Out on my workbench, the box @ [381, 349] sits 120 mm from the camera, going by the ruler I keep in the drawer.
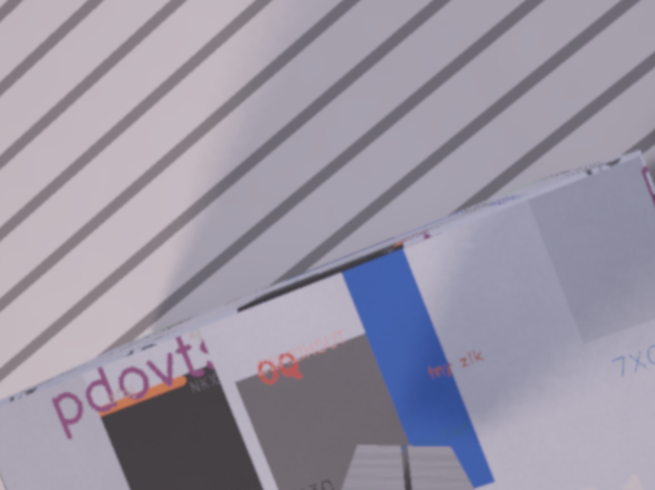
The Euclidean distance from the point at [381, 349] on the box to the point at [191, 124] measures 115 mm.
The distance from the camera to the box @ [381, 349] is 120 mm.
